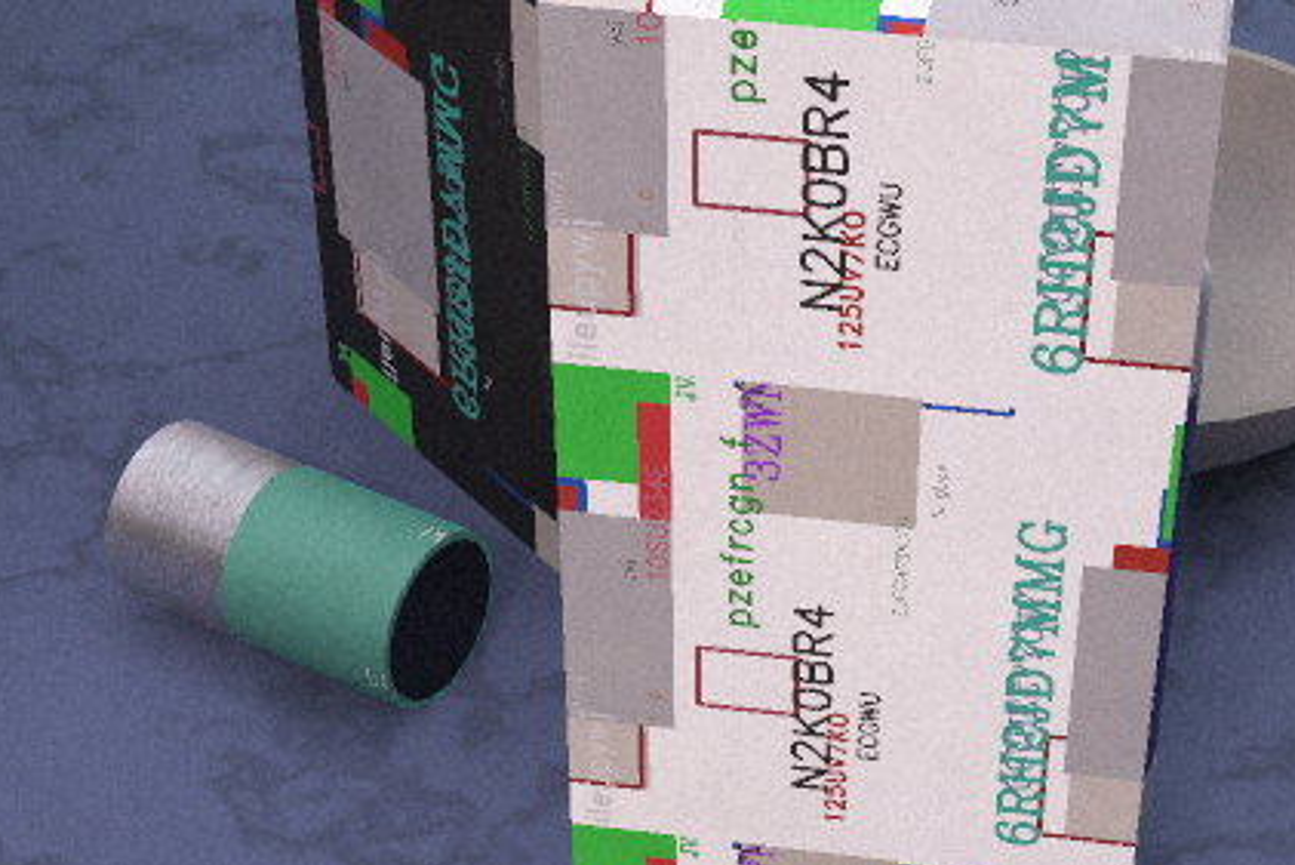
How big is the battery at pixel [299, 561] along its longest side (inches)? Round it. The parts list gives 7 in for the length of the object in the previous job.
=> 3 in
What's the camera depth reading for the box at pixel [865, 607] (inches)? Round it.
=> 15 in
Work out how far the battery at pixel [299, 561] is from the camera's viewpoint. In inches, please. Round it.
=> 22 in
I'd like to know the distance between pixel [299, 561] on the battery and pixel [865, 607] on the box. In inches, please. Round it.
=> 8 in
